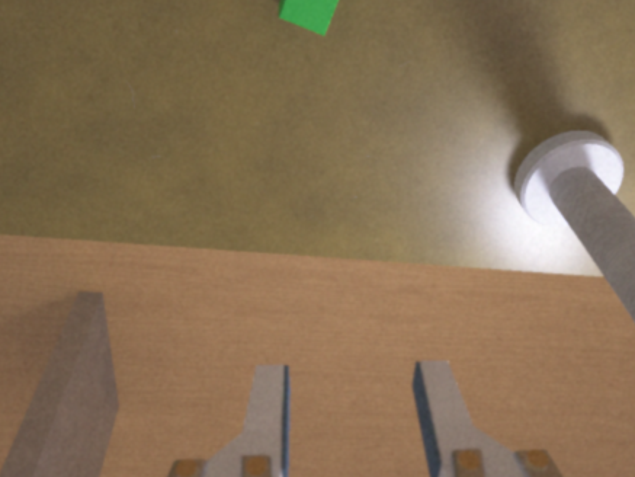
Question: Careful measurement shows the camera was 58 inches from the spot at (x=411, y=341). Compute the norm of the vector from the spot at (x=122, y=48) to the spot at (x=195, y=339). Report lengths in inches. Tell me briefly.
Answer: 45.6 inches

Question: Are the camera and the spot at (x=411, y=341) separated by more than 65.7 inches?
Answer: No.

